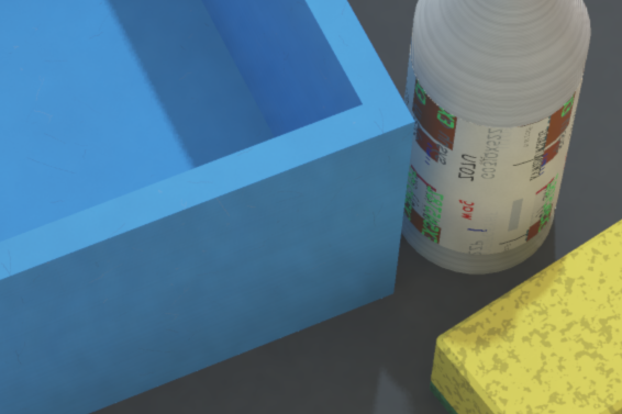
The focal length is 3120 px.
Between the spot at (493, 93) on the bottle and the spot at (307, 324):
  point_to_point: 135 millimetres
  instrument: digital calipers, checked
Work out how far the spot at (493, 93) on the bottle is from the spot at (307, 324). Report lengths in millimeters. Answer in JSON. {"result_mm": 135}
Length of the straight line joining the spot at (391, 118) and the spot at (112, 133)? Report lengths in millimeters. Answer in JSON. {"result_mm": 164}
